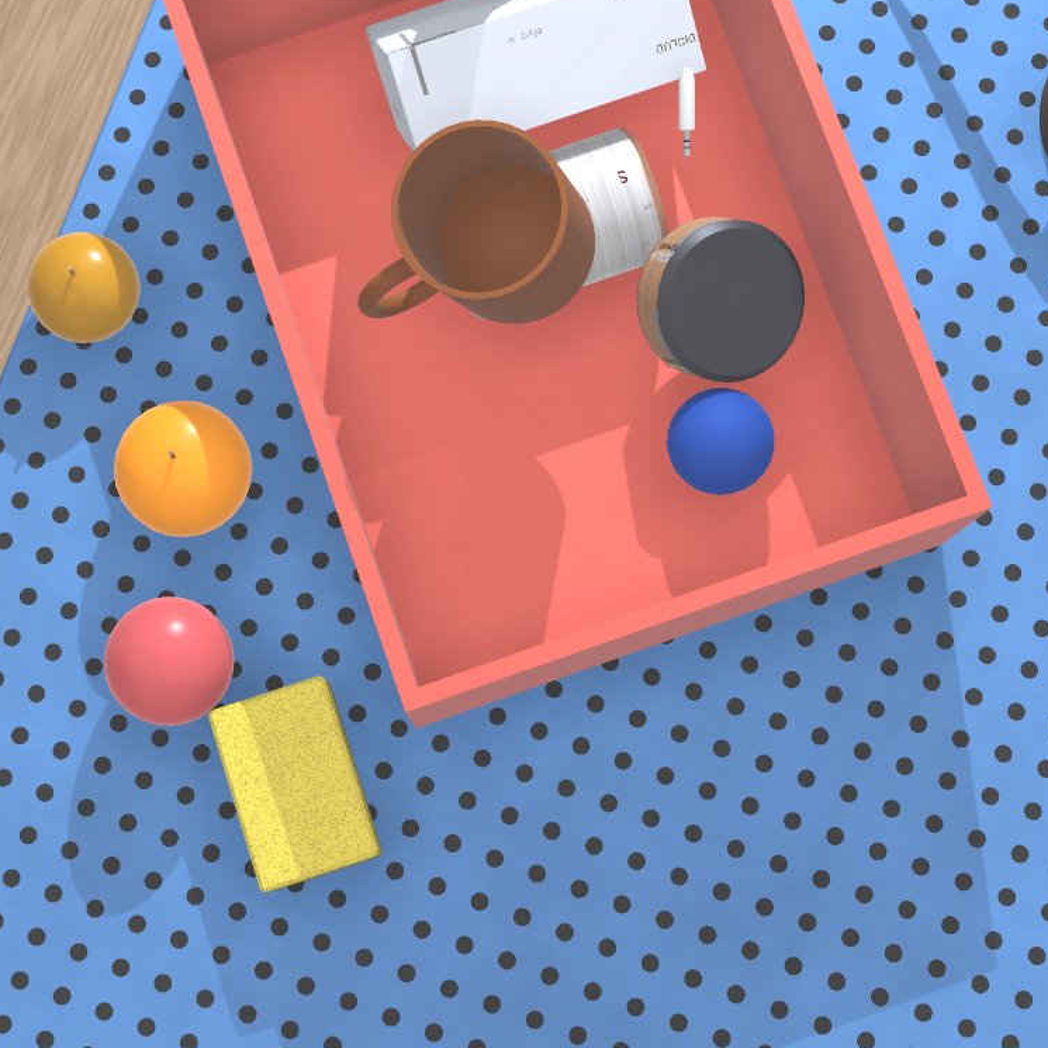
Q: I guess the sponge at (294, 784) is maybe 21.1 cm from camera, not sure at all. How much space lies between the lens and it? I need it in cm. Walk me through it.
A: Physical span ≈ 9.7 cm
Edges: (266, 692), (322, 873)
Apparent span = sqrt((322 - 266)^2 + (873 - 692)^2) = 189 px
Focal length ≈ 2080 px
Distance = focal length * physical span / apparent span = 2080 * 9.7 / 189 = 106.8 cm
